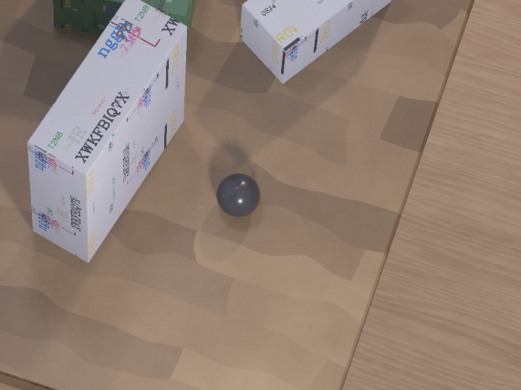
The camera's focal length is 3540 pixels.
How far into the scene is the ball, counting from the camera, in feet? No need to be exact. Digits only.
10
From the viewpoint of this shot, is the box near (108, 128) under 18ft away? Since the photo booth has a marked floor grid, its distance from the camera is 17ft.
Yes.
